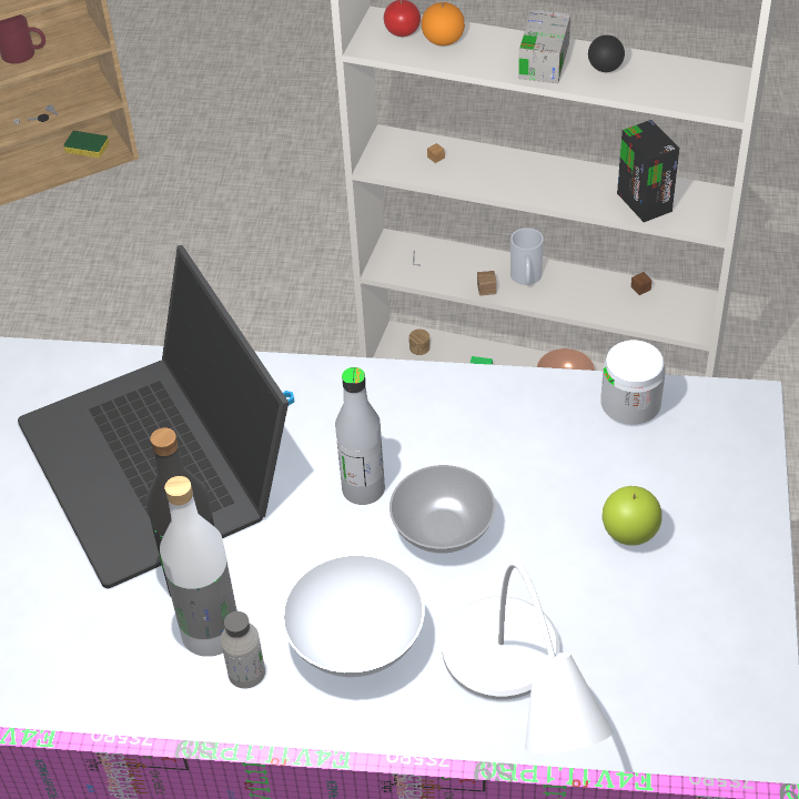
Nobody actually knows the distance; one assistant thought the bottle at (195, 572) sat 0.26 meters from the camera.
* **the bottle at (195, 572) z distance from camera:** 1.92 meters
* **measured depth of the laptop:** 2.34 meters
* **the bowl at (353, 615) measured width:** 0.18 meters
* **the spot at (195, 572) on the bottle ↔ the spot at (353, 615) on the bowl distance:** 0.26 meters
